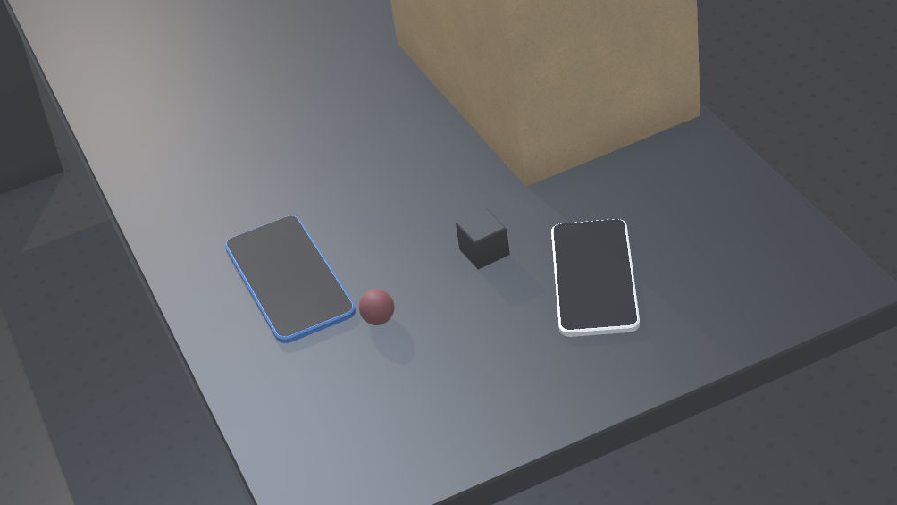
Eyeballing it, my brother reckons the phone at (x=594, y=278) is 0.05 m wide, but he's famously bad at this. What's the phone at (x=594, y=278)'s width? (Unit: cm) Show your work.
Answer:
Depth: about 151.4 cm
Endpoints: (555, 281), (632, 274)
Apparent span = sqrt((632 - 555)^2 + (281 - 274)^2) = 77 px
Focal length: about 1680 px
Actual span = depth * apparent span / focal length = 151.4 * 77 / 1680 = 6.9 cm
